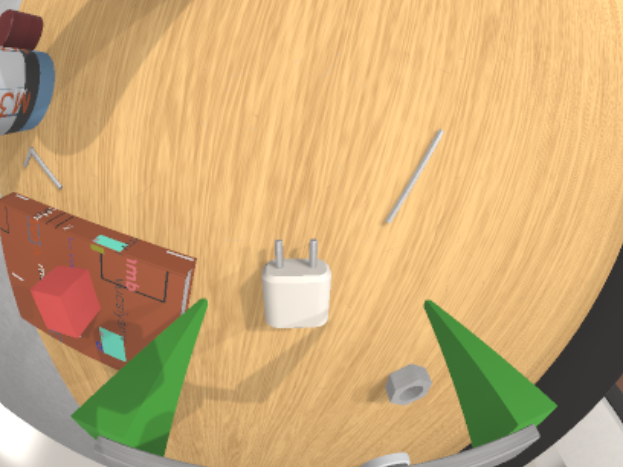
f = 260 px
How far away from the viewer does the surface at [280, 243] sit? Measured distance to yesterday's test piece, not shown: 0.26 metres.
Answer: 0.14 metres.
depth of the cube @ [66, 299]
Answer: 0.102 metres.
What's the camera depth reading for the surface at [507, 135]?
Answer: 0.14 metres.
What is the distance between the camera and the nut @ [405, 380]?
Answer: 0.2 metres.
